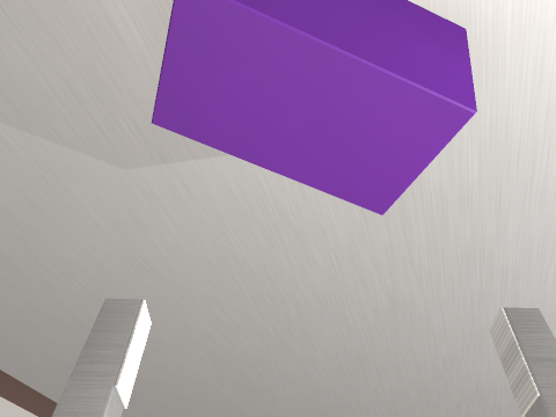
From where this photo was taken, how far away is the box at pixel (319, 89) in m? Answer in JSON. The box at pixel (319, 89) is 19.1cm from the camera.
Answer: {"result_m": 0.191}
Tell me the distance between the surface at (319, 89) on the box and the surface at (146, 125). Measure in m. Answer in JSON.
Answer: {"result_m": 0.169}
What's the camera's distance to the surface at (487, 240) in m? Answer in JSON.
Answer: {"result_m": 0.341}
